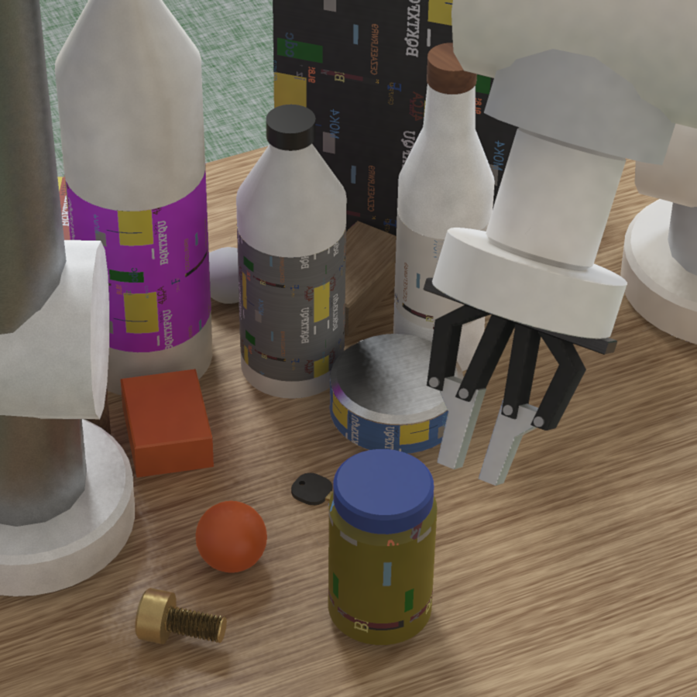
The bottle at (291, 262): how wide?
That'd be about 0.07 meters.
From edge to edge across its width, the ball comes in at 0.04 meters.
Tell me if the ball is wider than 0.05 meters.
No.
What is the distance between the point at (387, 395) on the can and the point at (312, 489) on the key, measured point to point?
It comes to 0.07 meters.
